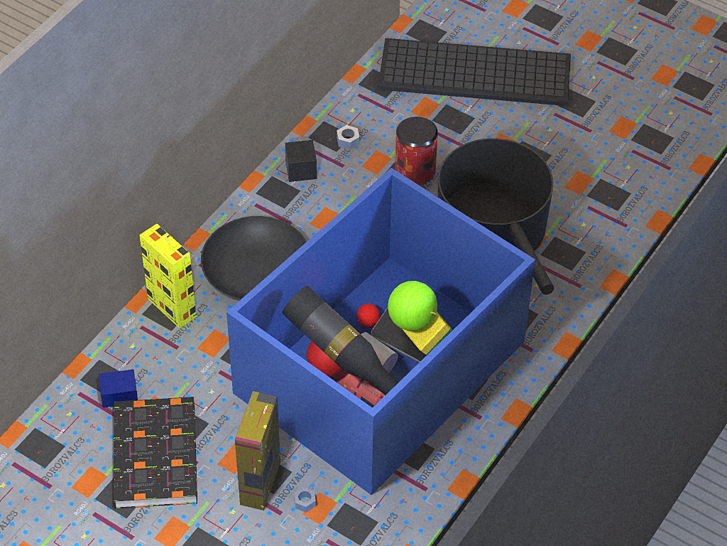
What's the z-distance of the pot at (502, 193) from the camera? About 3.31 meters.
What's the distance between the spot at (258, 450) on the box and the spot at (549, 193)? About 0.77 meters.
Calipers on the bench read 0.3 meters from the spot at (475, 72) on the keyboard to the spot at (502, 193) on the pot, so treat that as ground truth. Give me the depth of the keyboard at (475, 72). About 3.51 meters.
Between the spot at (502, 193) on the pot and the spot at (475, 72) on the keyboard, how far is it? 0.3 meters.
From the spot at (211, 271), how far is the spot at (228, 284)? About 0.04 meters.
